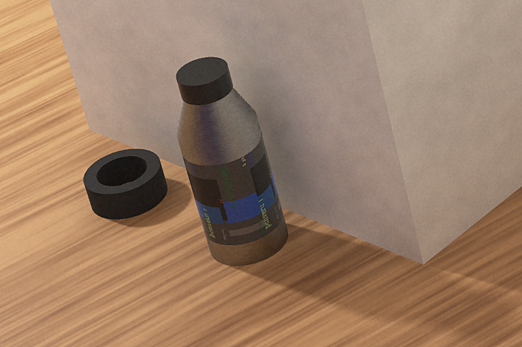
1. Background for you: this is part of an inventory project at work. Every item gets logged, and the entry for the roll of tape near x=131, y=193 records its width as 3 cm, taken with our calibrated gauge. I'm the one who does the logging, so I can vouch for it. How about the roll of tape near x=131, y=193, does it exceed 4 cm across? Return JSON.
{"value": false}
